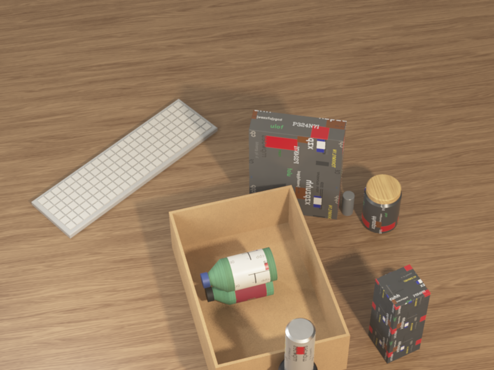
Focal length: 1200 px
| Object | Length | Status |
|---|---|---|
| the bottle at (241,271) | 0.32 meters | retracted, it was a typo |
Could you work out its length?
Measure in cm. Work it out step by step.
Distance from the camera ≈ 234.1 cm
Edges: (201, 281), (275, 263)
Apparent span = √((275 - 201)² + (281 - 263)²) = 76 px
Physical span = distance from the camera × apparent span / focal length = 234.1 × 76 / 1200 = 14.8 cm
